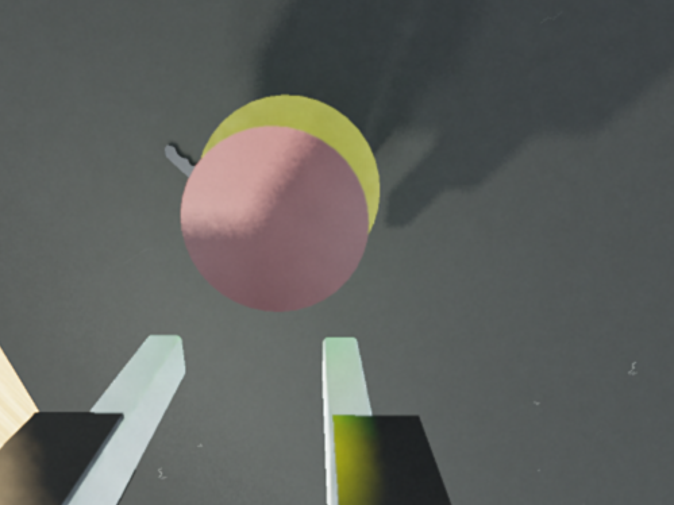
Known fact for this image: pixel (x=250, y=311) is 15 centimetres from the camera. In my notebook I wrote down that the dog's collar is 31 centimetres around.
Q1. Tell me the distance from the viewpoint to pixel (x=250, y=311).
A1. 15 centimetres

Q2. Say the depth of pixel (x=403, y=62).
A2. 13 centimetres

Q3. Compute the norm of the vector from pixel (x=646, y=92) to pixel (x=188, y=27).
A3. 15.7 centimetres

